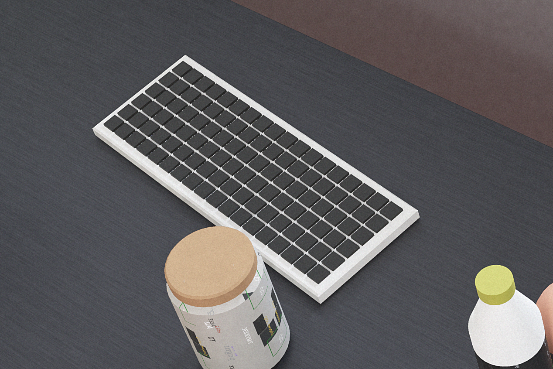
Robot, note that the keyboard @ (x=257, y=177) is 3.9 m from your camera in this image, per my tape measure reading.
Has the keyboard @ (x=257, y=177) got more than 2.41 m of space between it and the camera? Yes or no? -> yes
